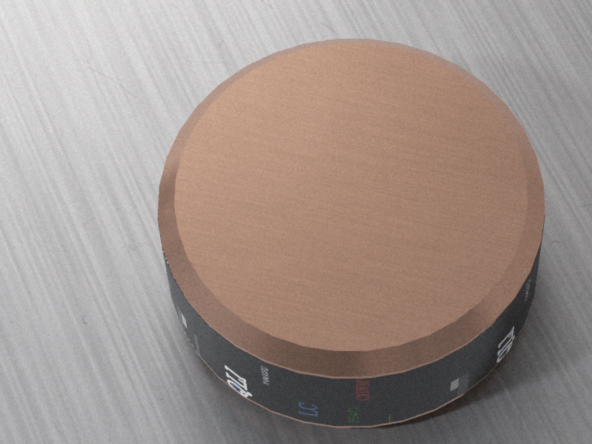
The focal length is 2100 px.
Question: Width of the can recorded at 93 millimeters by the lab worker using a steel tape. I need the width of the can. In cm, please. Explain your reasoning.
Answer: Physical size = 9.3 cm (given)
So the width is 9.3 cm.
